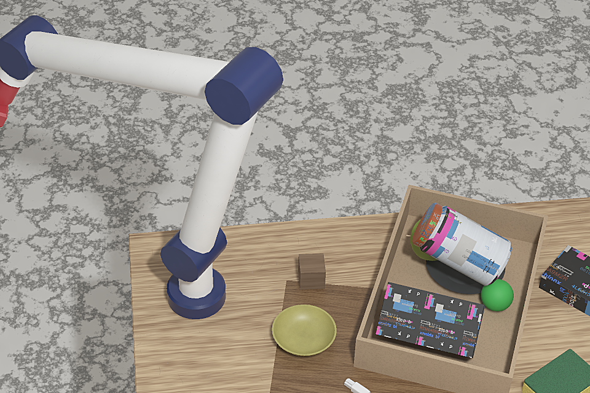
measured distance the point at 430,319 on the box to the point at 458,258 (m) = 0.12
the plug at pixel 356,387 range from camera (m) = 2.04
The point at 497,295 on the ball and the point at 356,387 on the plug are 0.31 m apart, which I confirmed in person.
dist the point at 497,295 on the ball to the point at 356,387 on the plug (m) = 0.31
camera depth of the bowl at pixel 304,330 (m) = 2.19
